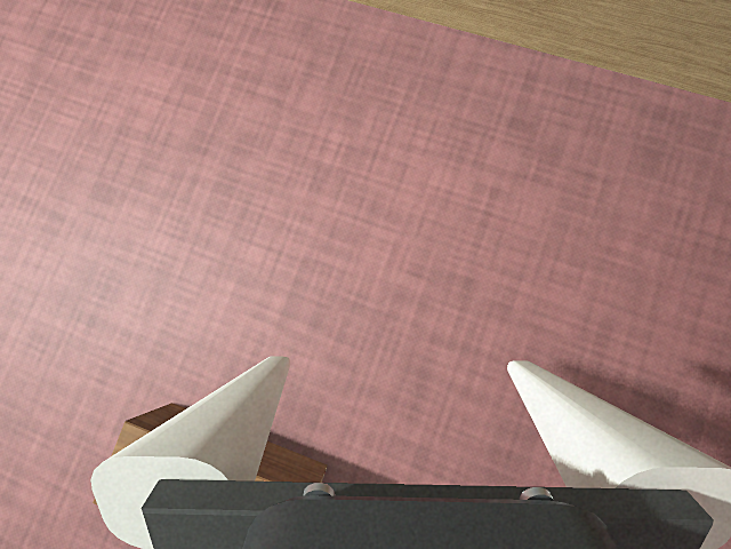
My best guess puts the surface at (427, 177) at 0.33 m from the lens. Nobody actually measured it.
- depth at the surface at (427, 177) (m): 0.227
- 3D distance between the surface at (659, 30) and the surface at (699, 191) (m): 1.122
